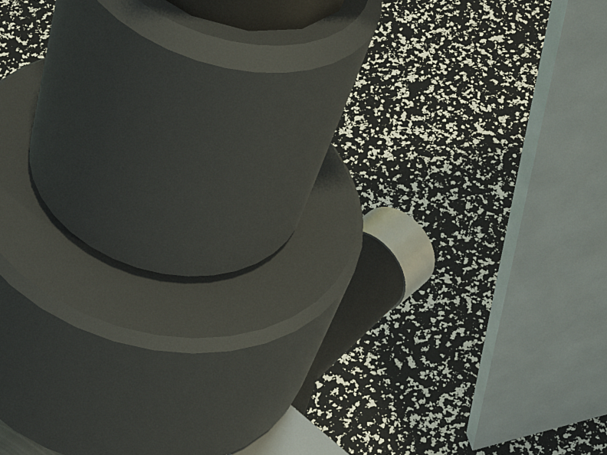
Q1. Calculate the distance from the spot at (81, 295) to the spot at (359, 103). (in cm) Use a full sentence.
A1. The straight-line distance between the spot at (81, 295) and the spot at (359, 103) is 145.3 cm.

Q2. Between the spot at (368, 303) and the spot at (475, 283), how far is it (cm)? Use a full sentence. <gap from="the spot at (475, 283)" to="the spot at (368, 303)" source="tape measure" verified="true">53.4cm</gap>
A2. The 3D distance between the spot at (475, 283) and the spot at (368, 303) comes to 53.4 cm.

